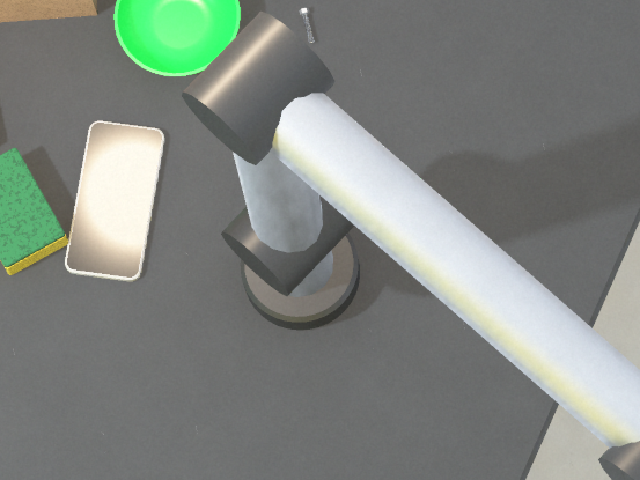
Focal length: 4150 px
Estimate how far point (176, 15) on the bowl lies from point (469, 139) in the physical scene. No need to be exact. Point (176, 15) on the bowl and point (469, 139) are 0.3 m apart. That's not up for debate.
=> 0.3 m
